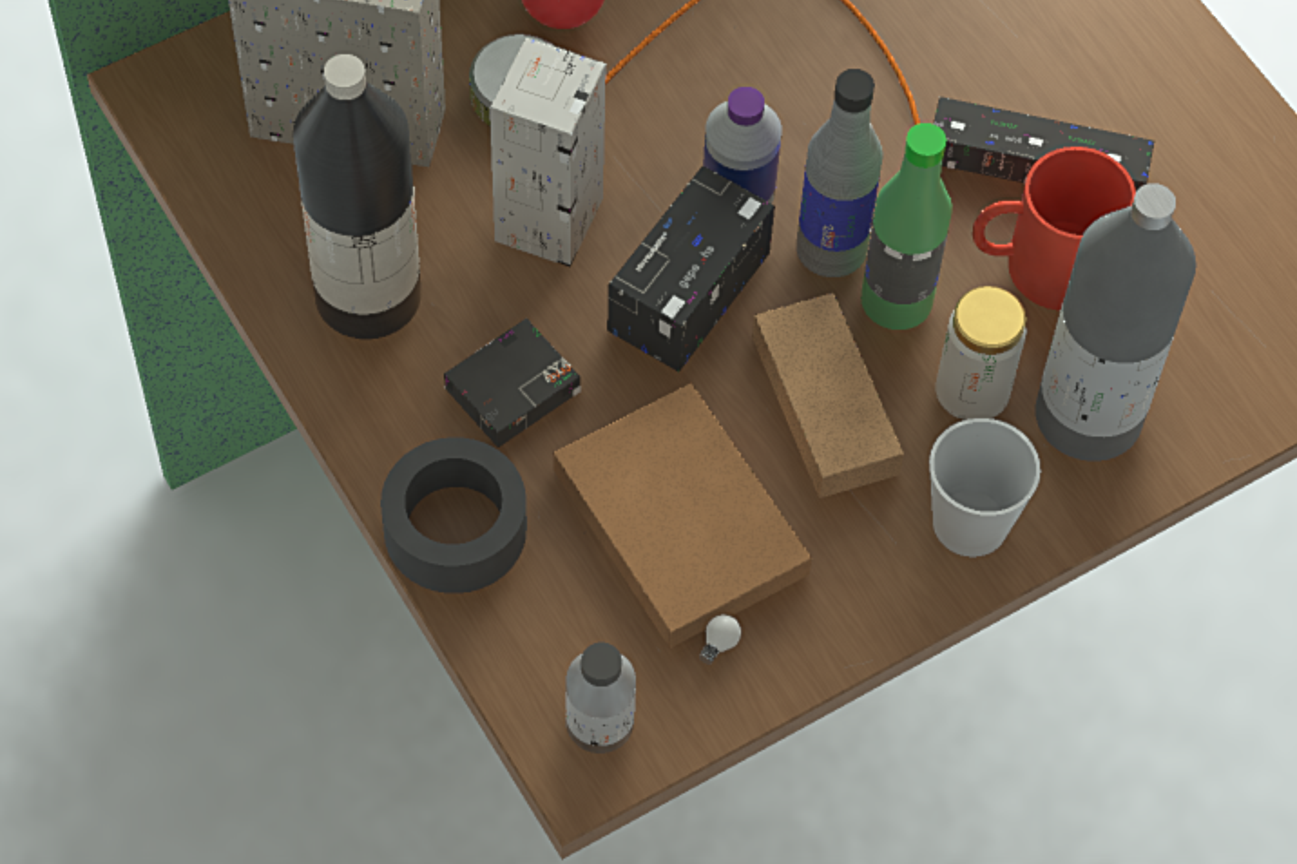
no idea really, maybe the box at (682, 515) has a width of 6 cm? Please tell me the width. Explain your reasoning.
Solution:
Distance from the camera ~ 235.8 cm
Edges: (611, 559), (749, 469)
Size in pixels = sqrt((749 - 611)**2 + (559 - 469)**2) = 165 px
Focal length ~ 3010 px
Physical size = distance from the camera * size in pixels / focal length = 235.8 * 165 / 3010 = 12.9 cm
